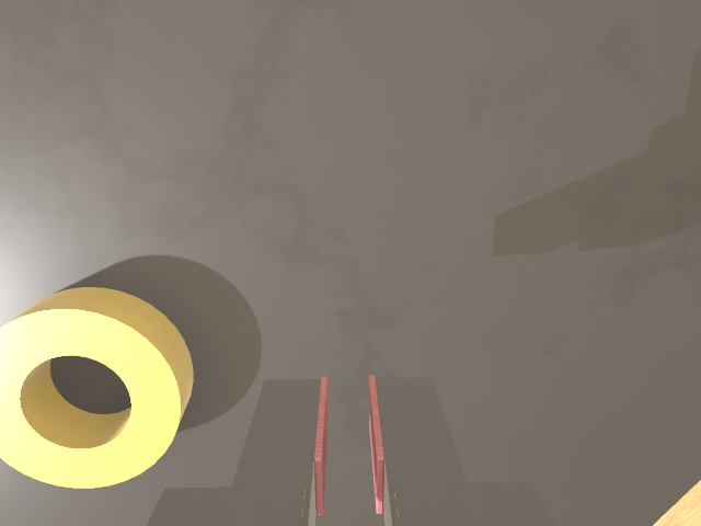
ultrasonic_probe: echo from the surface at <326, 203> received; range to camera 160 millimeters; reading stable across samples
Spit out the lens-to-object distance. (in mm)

160

